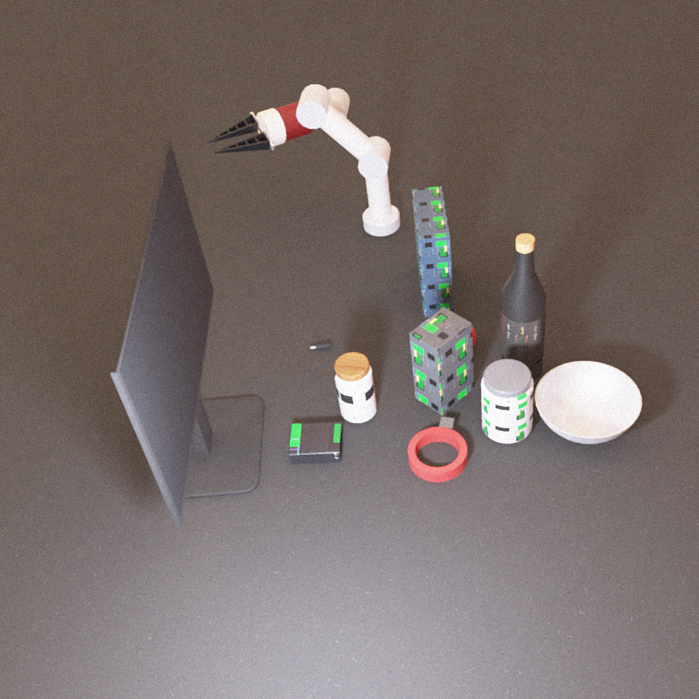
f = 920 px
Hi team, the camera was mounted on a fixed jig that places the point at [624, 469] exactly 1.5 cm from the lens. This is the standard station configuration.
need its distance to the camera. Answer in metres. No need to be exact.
Roughly 1.5 metres. The 1.5 cm figure must have the wrong number or unit.
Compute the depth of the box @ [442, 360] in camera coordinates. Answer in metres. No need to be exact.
1.6 metres
